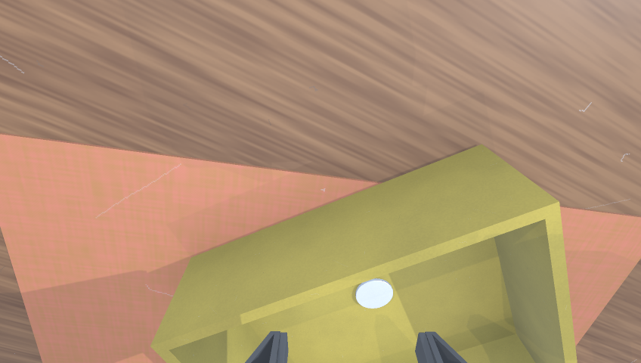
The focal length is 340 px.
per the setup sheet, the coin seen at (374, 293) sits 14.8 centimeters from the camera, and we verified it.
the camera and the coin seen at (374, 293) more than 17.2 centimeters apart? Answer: no
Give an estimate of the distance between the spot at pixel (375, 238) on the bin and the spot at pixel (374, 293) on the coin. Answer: about 5.7 centimeters
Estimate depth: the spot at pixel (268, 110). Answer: about 11.5 centimeters
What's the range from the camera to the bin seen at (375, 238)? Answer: about 10.2 centimeters
